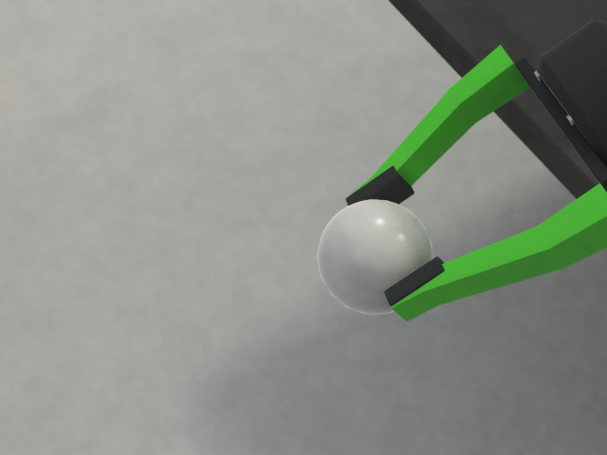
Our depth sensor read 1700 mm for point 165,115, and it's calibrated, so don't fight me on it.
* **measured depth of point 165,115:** 1700 mm
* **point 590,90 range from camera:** 445 mm
